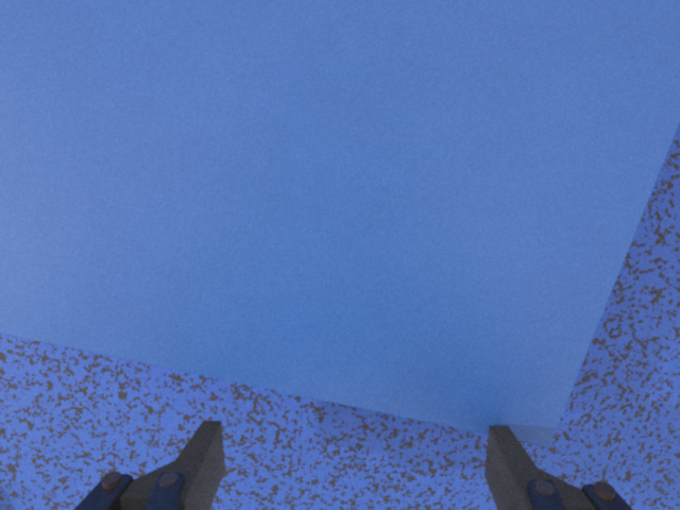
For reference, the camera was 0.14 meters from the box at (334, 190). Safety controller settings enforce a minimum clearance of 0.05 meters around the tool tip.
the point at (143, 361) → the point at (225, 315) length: 0.034 meters
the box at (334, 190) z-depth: 0.14 meters
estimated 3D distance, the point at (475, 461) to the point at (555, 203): 0.121 meters
